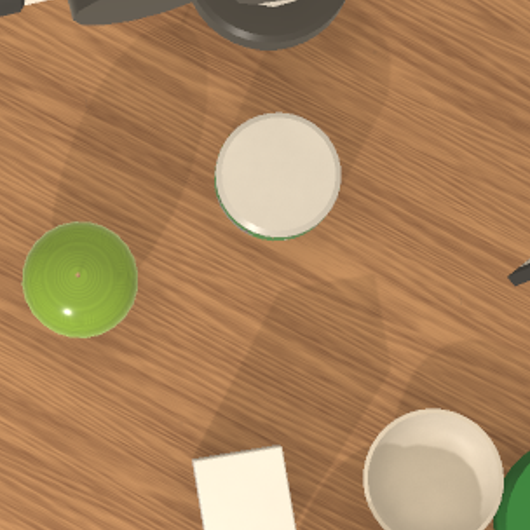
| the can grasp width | 0.08 m |
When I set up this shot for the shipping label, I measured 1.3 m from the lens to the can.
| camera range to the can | 1.3 m |
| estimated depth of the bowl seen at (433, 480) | 1.31 m |
